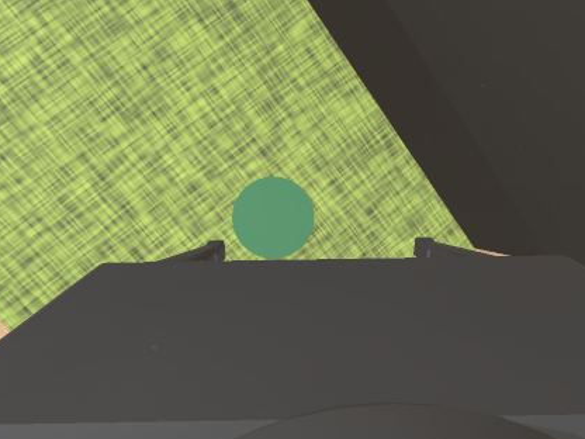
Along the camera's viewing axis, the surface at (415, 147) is 1.01 meters out.
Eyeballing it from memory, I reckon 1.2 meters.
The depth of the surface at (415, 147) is 1.01 meters.
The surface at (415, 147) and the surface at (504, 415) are 1.063 meters apart.
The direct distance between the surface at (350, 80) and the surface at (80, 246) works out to 0.372 meters.
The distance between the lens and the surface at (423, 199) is 0.417 meters.
